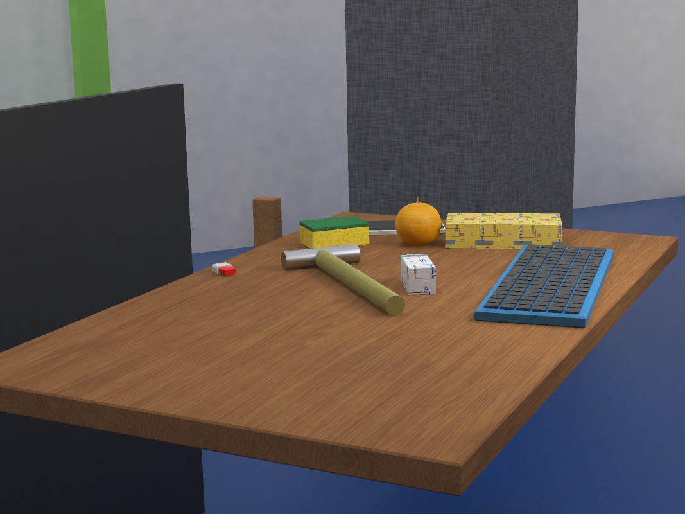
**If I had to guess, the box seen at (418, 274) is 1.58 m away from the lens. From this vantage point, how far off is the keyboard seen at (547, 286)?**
About 1.47 m

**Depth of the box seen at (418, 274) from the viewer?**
About 1.5 m

